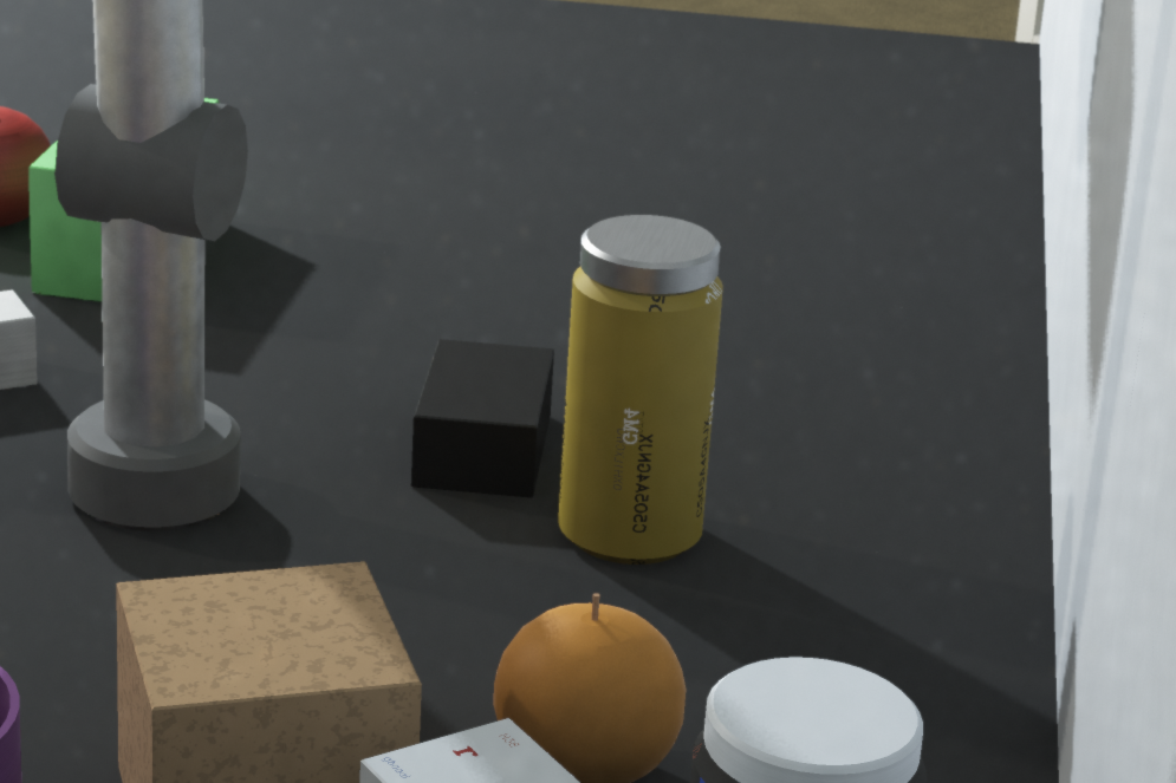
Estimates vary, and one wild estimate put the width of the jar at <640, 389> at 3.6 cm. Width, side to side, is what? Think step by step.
Depth ≈ 115.7 cm
Endpoints: (566, 383), (712, 395)
Span in the image = √((712 − 566)² + (395 − 383)²) = 146 px
Focal length ≈ 2730 px
Real span = depth × span in the image ÷ focal length = 115.7 × 146 ÷ 2730 = 6.2 cm
